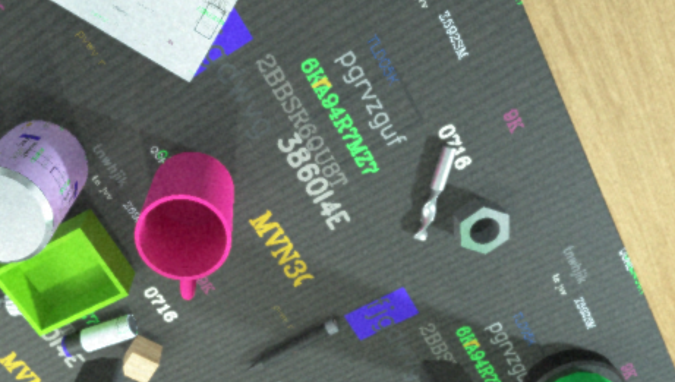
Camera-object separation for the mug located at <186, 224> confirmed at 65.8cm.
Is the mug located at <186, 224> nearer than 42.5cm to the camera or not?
No
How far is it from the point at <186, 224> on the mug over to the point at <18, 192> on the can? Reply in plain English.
Taking depth into account, the point at <186, 224> on the mug and the point at <18, 192> on the can are 21.2cm apart.
